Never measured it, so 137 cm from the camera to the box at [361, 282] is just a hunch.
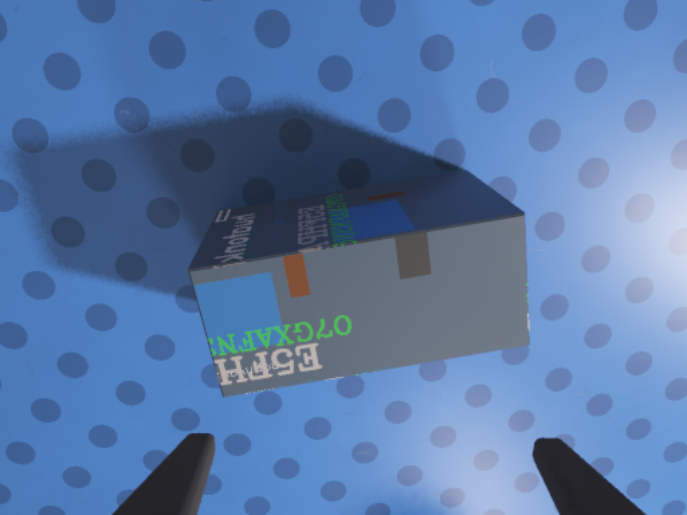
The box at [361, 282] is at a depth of 20 cm.
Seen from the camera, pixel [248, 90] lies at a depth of 25 cm.
